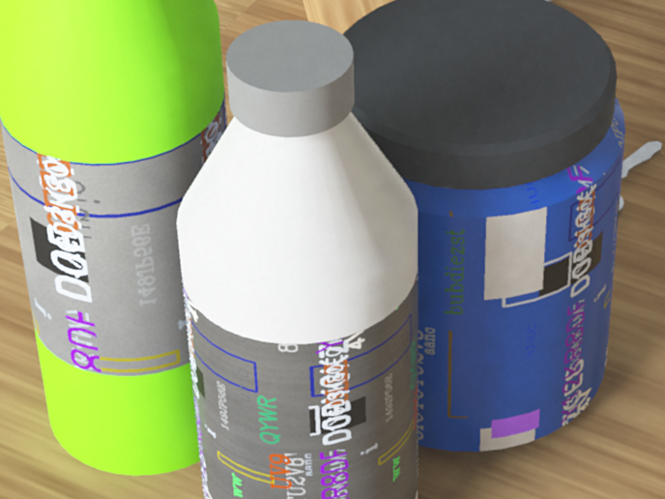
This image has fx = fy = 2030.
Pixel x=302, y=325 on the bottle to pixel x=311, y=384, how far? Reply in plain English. It comes to 2 centimeters.
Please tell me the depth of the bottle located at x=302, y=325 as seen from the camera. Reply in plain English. I'd estimate 49.5 centimeters.
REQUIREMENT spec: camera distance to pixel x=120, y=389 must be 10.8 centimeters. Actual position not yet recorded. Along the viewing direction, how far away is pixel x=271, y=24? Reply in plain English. I'd say 49.1 centimeters.
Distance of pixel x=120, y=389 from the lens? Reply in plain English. Its depth is about 57.7 centimeters.
